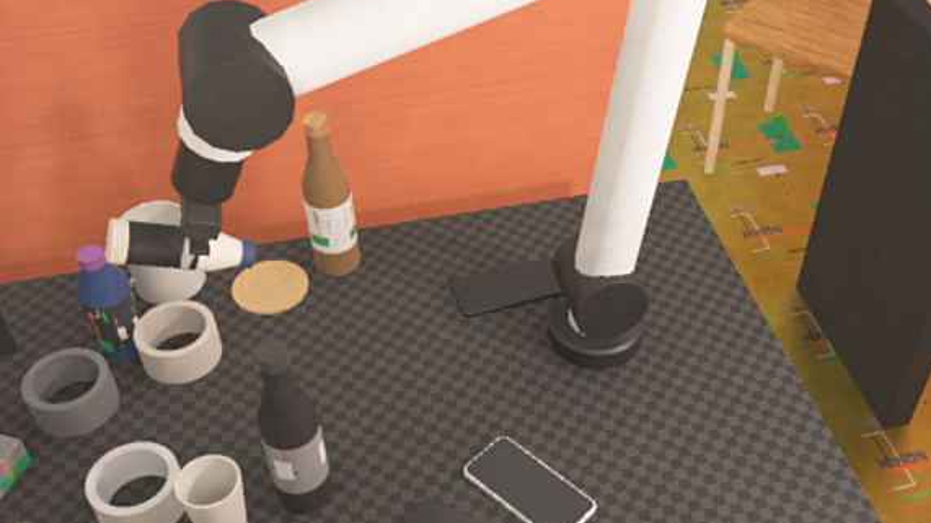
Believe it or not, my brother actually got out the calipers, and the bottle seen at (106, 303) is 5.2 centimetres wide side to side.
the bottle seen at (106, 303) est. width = 5.2 centimetres
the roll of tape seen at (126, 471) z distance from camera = 102.9 centimetres
